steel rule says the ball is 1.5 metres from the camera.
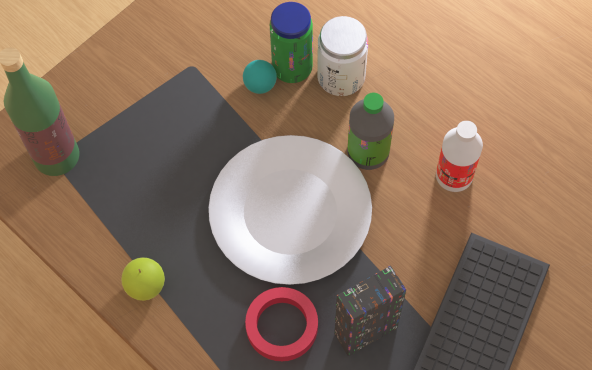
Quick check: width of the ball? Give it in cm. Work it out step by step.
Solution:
Depth = 150.0 cm (given)
Edges: (243, 76), (276, 76)
Apparent span = 276 - 243 = 33 px
Focal length ≈ 1060 px
Physical span = depth × apparent span / focal length = 150.0 × 33 / 1060 = 4.7 cm
